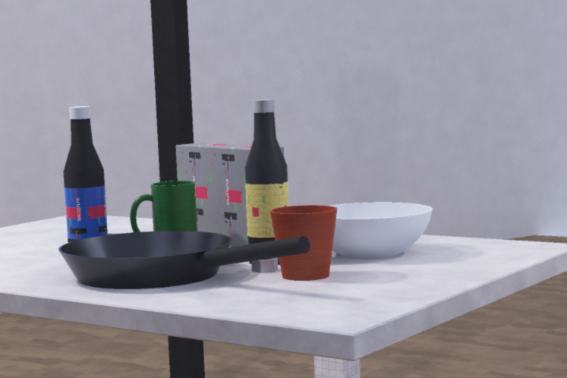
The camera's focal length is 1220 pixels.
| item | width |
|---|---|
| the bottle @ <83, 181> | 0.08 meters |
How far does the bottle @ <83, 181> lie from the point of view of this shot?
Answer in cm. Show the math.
Physical span: about 8.0 cm (your figure)
Edges: (63, 175), (103, 172)
Apparent span = sqrt((103 - 63)^2 + (175 - 172)^2) = 40 px
Distance = focal length * physical span / apparent span = 1220 * 8.0 / 40 = 244.0 cm
